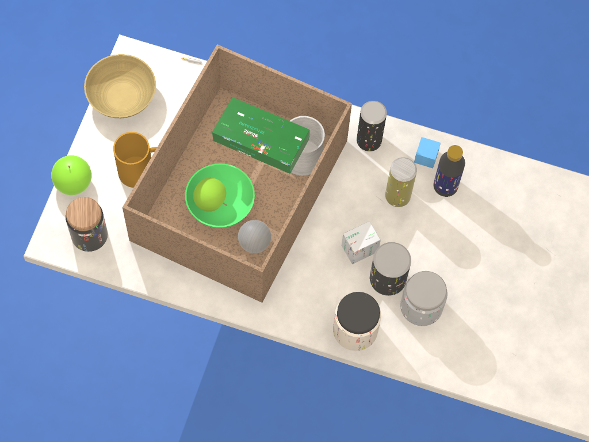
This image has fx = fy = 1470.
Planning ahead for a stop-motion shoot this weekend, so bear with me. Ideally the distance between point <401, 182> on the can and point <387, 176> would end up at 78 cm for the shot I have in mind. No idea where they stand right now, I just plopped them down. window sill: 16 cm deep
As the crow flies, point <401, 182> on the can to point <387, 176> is 14 cm.
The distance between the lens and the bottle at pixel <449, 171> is 293 cm.
